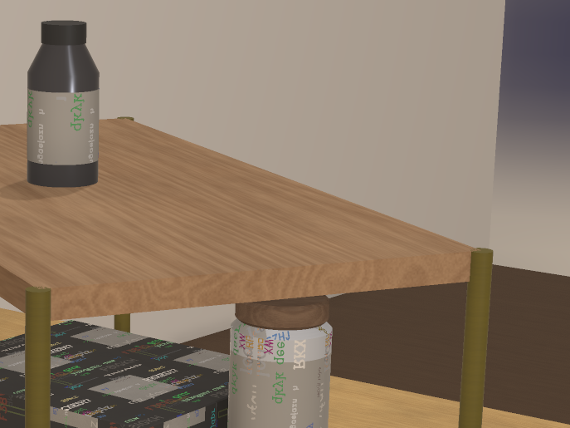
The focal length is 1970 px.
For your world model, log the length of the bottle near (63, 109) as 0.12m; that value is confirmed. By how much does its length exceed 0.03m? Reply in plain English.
Going by the figure you gave, it's 0.09m.

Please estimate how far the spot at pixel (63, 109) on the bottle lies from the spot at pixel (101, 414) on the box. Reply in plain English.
Going straight from the spot at pixel (63, 109) on the bottle to the spot at pixel (101, 414) on the box covers 0.23m.

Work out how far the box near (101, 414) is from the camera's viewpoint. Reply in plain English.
Relative to the camera, the box near (101, 414) sits at a depth of 1.35m.

